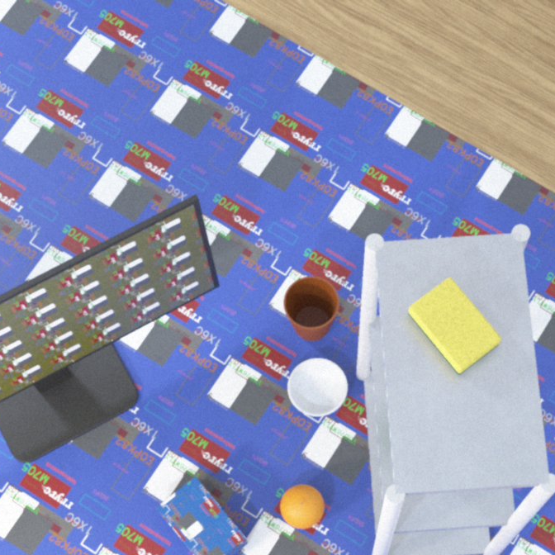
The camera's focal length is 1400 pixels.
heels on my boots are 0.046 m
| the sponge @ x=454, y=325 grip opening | 0.06 m |
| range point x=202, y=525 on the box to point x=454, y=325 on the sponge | 0.69 m |
